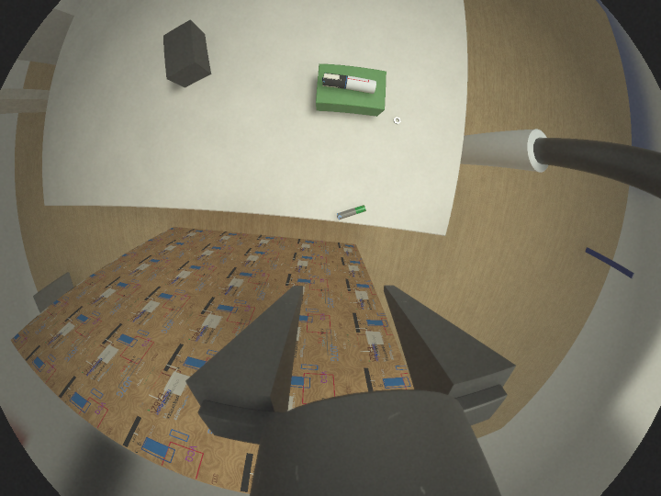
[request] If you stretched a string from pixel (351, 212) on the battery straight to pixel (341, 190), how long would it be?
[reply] I get 36 mm.
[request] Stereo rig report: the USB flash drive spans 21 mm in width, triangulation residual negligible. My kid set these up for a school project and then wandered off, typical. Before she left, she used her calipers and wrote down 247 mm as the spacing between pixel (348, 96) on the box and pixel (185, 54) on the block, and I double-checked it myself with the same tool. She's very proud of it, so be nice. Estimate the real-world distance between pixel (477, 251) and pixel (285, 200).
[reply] Straight line: 1435 mm.
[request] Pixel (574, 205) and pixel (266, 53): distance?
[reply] It comes to 2536 mm.
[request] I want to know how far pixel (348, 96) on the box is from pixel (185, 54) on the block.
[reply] I get 247 mm.
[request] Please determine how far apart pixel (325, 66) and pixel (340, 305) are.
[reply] It comes to 610 mm.
